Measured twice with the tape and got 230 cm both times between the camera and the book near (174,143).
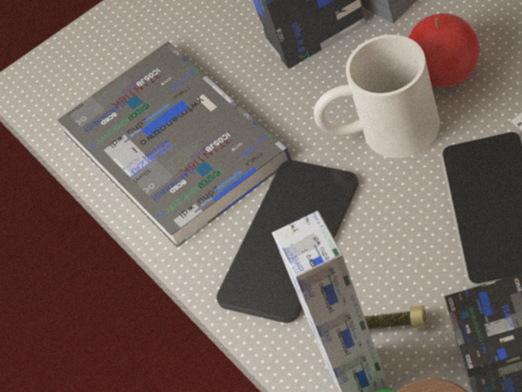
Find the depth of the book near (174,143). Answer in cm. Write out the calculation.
Distance ≈ 230.0 cm (given)
Answer: 230.0 cm
